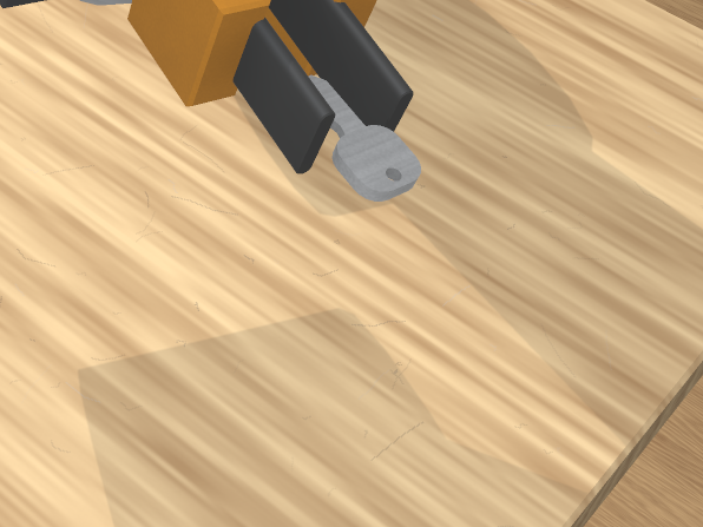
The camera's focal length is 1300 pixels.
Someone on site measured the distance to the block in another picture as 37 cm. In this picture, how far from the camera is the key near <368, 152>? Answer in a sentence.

The key near <368, 152> has a depth from the camera of 31 cm.

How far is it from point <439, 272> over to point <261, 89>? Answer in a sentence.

The distance from point <439, 272> to point <261, 89> is 19 cm.

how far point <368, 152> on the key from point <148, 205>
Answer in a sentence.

The distance from point <368, 152> on the key to point <148, 205> is 21 cm.

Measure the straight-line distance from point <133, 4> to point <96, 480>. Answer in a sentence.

The 3D distance between point <133, 4> and point <96, 480> comes to 18 cm.

